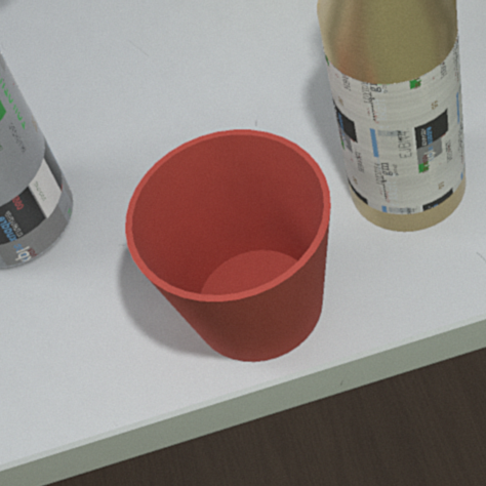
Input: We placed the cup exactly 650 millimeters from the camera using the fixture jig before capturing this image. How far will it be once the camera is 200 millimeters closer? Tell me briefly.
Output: That would be 450 millimeters.
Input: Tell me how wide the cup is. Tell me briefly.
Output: The width of the cup is 96 millimeters.
